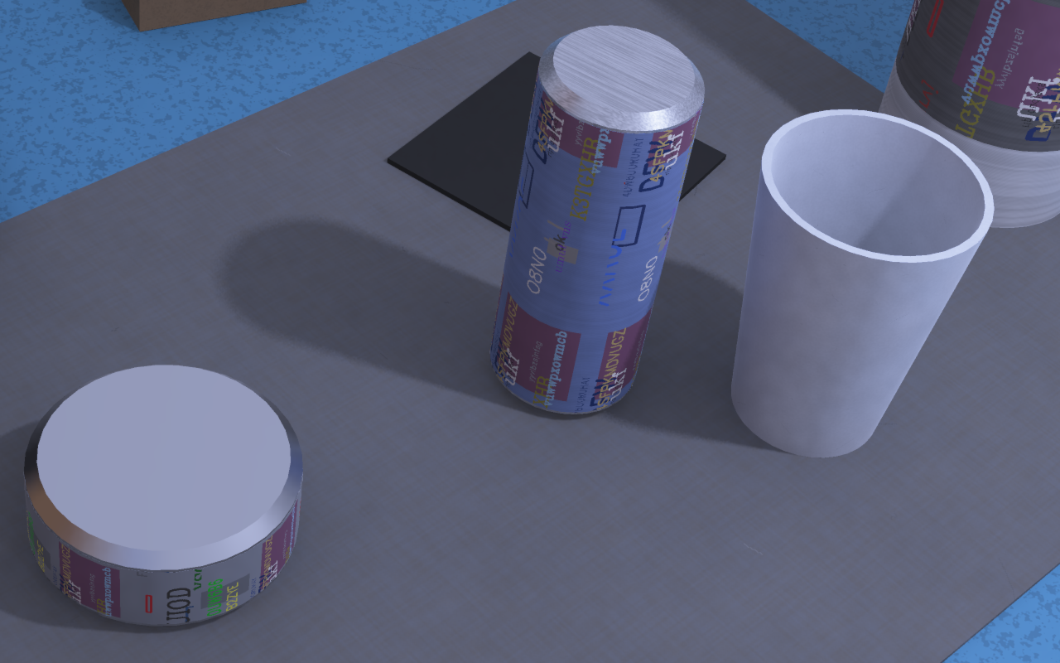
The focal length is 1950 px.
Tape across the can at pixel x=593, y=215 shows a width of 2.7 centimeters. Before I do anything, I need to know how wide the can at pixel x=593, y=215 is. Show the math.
Real size ≈ 2.7 cm (your figure)
There's nothing to calculate: the width is 2.7 cm.
